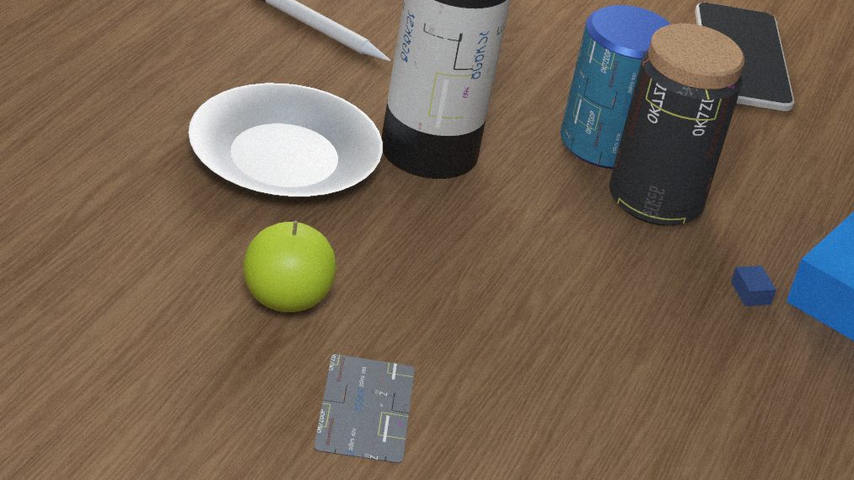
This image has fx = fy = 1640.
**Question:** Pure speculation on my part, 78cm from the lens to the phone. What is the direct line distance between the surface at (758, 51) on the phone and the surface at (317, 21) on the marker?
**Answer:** about 39.4cm

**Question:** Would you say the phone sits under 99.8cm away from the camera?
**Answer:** no

